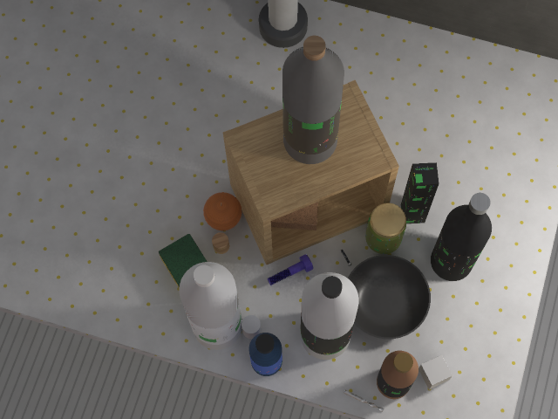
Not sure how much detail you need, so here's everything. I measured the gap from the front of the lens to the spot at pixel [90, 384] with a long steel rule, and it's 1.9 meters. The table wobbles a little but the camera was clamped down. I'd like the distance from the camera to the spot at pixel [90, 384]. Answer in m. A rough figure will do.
It's 1.9 meters away.
